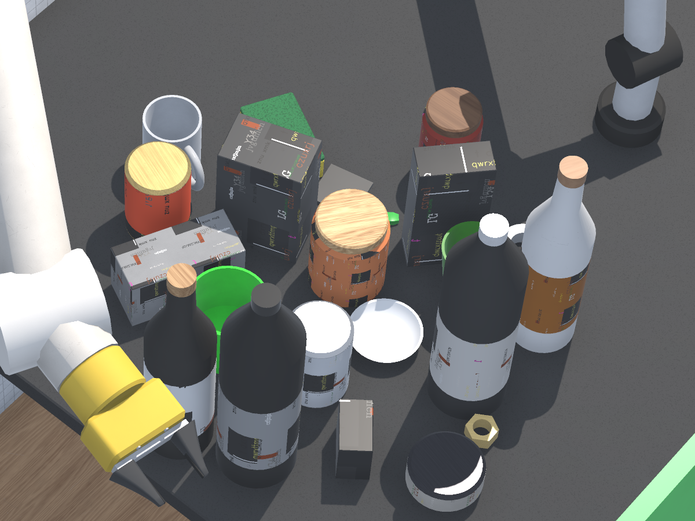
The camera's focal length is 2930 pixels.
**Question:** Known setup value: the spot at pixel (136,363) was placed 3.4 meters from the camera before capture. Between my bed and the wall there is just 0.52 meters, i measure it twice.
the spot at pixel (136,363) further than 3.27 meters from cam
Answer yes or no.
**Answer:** yes

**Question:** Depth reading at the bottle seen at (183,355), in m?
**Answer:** The depth is 3.16 meters.

